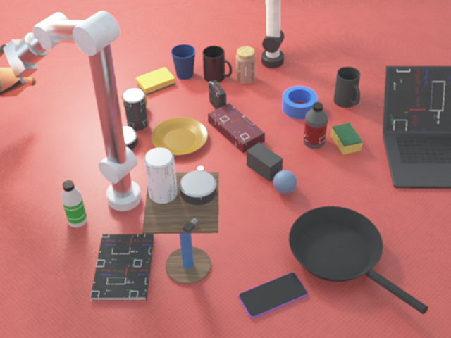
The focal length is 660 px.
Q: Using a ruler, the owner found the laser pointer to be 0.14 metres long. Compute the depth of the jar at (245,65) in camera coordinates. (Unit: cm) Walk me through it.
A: True size ≈ 12.5 cm
Edges: (245, 46), (245, 84)
Apparent size = 84 − 46 = 38 px
Distance = focal length × true size / apparent size = 660 × 12.5 / 38 = 217.1 cm
